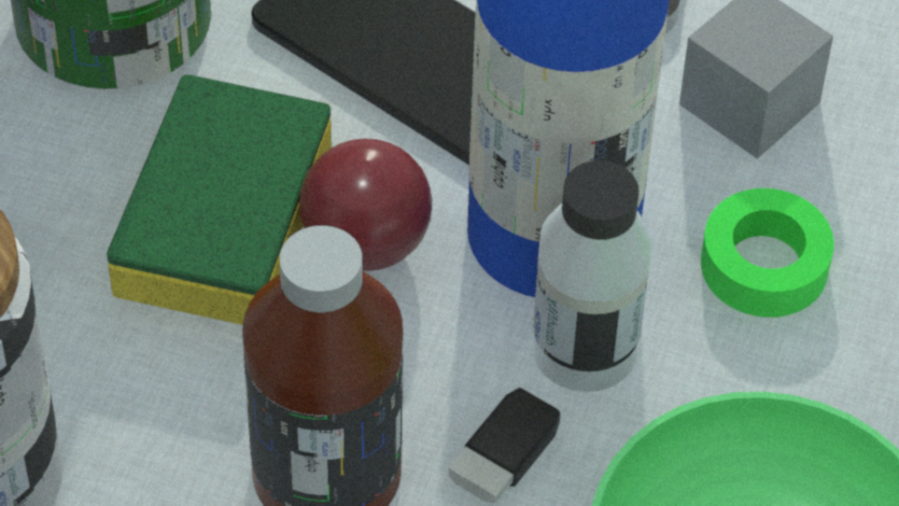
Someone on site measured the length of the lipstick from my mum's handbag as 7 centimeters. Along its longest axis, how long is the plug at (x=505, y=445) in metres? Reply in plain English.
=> The longest visible dimension of the plug at (x=505, y=445) is 0.05 m.
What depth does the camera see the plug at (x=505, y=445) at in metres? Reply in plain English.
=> The camera is separated from the plug at (x=505, y=445) by 1.089 m.
